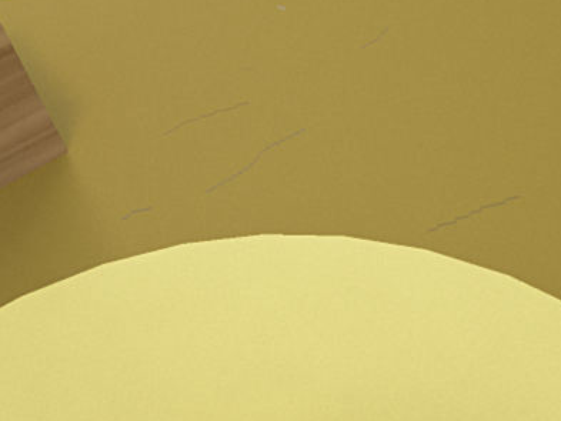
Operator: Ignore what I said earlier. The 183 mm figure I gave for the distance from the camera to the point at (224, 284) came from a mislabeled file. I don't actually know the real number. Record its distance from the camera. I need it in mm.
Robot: 144 mm
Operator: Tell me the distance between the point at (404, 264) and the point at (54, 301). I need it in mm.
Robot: 71 mm
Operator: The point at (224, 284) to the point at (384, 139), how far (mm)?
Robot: 65 mm
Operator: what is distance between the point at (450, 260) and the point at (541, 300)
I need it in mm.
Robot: 19 mm
